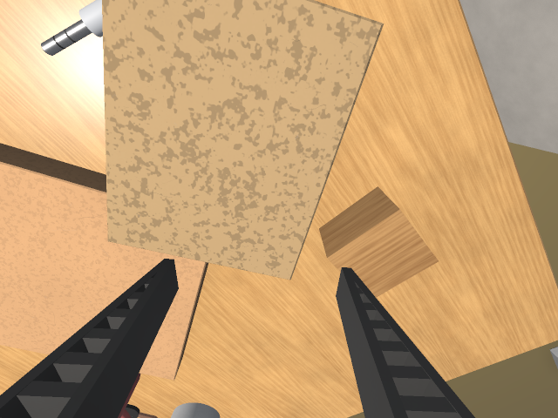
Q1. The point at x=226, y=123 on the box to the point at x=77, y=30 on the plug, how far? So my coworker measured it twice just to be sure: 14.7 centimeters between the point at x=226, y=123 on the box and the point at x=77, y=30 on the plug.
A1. 14.7 centimeters

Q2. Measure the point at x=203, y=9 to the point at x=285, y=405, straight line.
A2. approximately 44.9 centimeters

